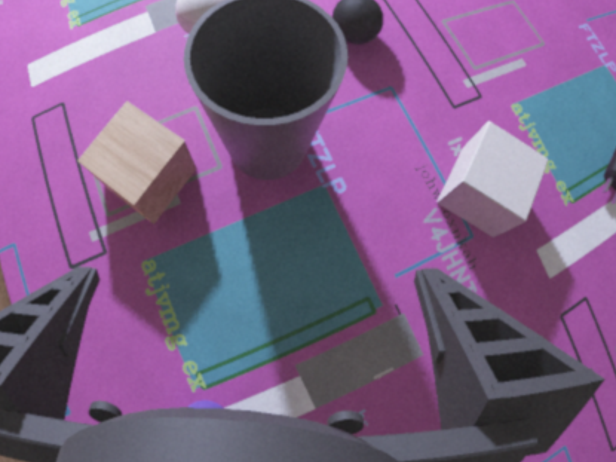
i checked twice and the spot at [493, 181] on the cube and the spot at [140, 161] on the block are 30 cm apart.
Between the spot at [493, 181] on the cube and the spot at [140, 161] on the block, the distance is 30 cm.
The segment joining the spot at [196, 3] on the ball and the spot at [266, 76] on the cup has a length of 11 cm.
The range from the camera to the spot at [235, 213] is 43 cm.
